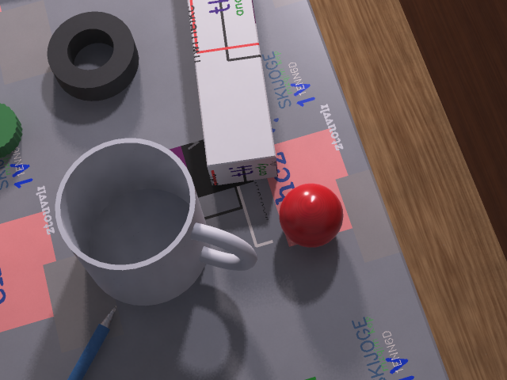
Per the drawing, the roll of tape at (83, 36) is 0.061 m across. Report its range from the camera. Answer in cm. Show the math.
Real size ≈ 6.1 cm (as stated)
Endpoints: (53, 70), (134, 41)
Size in pixels = √((134 − 53)² + (70 − 41)²) = 86 px
Focal length ≈ 950 px
Distance from the camera = focal length × real size ÷ size in pixels = 950 × 6.1 ÷ 86 = 67.4 cm
